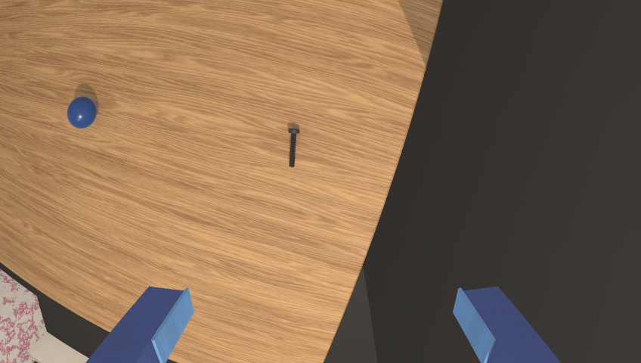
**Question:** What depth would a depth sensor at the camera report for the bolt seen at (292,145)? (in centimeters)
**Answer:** 31.2 centimeters

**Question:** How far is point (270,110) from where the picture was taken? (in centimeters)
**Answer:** 31.1 centimeters

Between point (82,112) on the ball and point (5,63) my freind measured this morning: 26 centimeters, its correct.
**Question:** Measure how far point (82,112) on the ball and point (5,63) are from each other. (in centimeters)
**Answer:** 26 centimeters

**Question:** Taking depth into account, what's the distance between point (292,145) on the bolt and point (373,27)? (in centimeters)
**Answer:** 14.3 centimeters

